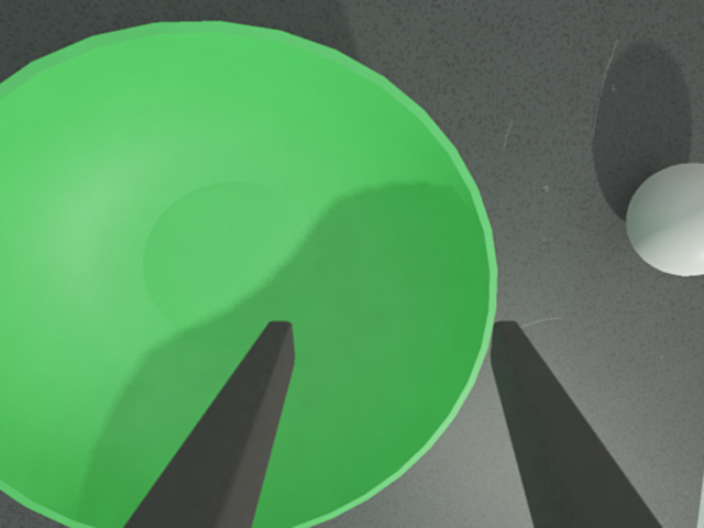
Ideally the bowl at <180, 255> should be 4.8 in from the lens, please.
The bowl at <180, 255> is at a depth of 9.5 in.
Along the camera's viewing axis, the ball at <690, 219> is 9.2 in out.
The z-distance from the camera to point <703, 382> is 13.4 in.
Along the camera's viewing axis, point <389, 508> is 12.7 in out.
